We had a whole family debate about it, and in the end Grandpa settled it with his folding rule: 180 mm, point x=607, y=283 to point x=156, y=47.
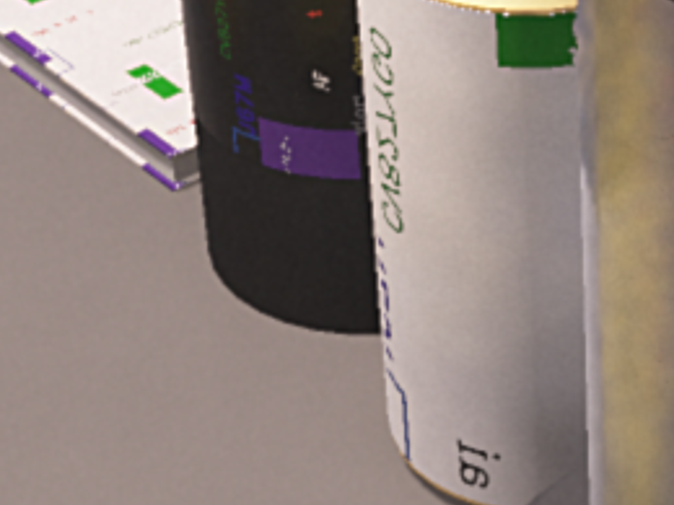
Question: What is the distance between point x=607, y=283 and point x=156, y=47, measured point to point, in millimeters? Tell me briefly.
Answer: The vector from point x=607, y=283 to point x=156, y=47 has a length of 180 mm.

